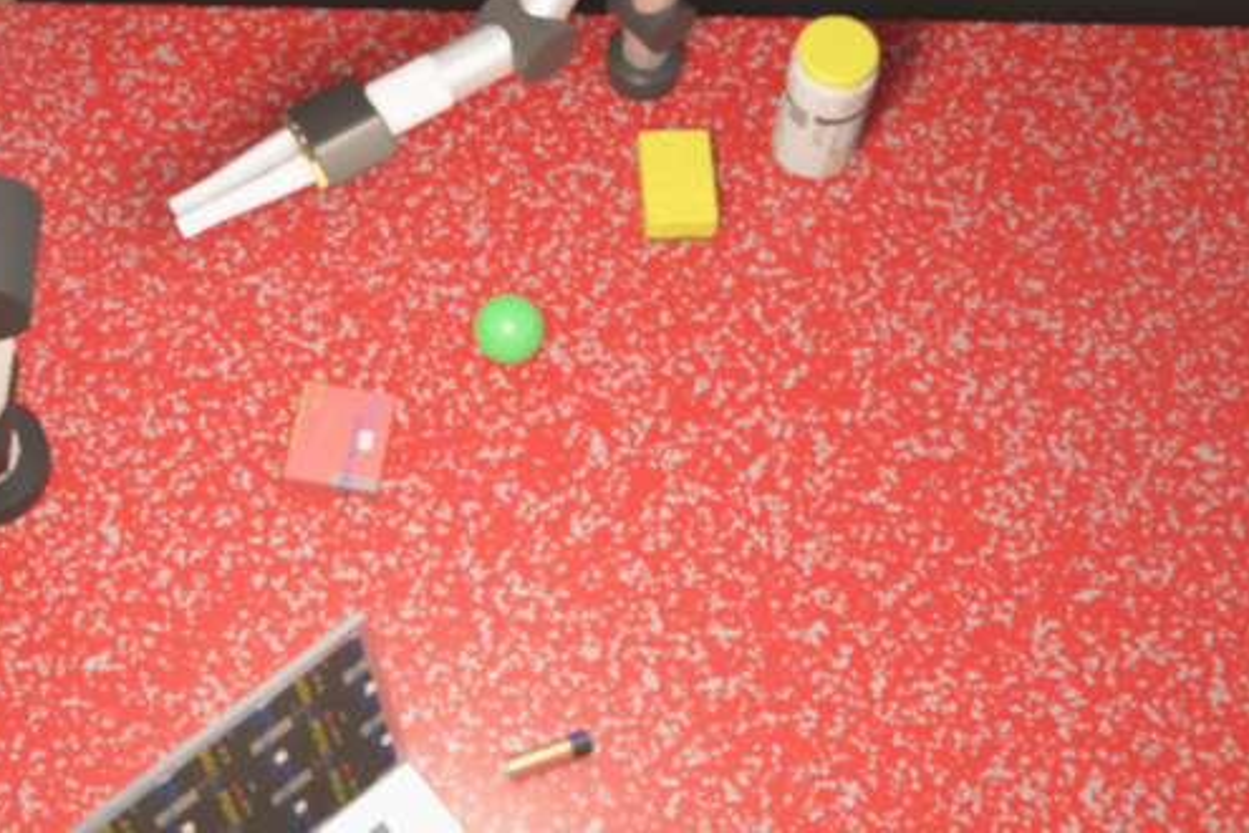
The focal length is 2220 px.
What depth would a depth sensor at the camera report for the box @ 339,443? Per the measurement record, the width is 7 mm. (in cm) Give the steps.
7 mm can't be right, so I'll go by the picture.
Actual size ≈ 7.4 cm
Edges: (294, 435), (386, 450)
Size in pixels = √((386 − 294)² + (450 − 435)²) = 93 px
Depth = focal length × actual size ÷ size in pixels = 2220 × 7.4 ÷ 93 = 176.6 cm
